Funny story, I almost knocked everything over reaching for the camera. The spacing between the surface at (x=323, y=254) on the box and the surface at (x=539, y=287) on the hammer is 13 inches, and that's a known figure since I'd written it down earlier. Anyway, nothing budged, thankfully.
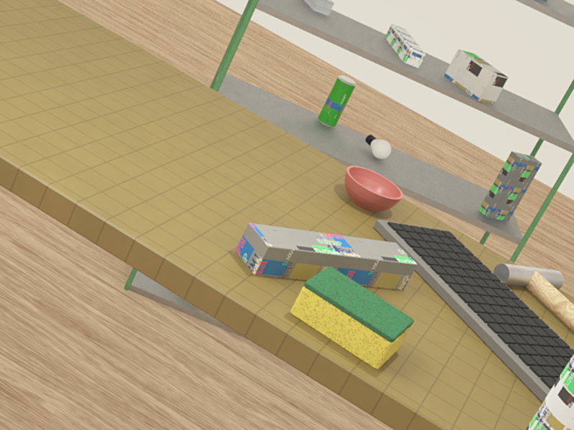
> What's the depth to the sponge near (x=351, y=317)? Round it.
37 inches
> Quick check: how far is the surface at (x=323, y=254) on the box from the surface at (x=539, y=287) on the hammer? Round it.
13 inches
